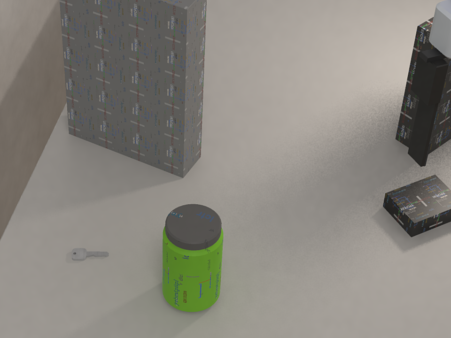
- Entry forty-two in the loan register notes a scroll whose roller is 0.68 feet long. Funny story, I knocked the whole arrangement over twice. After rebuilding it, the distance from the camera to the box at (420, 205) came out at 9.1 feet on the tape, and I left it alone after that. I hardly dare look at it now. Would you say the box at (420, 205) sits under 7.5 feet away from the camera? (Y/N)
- N
